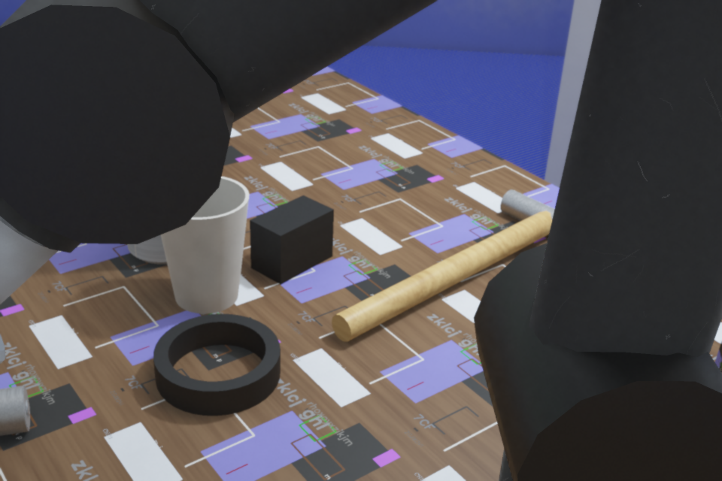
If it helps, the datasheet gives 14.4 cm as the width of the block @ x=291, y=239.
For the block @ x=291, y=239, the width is 14.4 cm.
